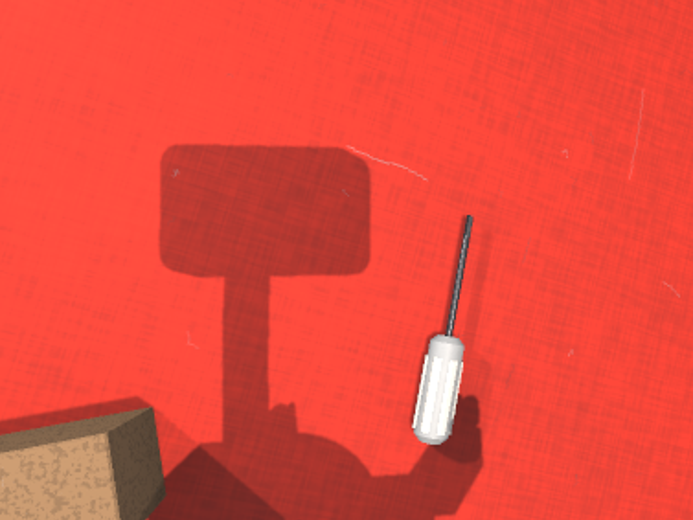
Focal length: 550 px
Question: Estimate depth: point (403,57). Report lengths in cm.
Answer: 26.2cm

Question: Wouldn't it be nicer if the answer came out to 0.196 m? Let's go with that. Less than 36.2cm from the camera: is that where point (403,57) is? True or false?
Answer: True

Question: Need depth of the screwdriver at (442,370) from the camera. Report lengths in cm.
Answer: 23.3cm

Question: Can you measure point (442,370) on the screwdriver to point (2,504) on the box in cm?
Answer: 15.6cm

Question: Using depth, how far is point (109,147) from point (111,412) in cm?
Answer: 11cm

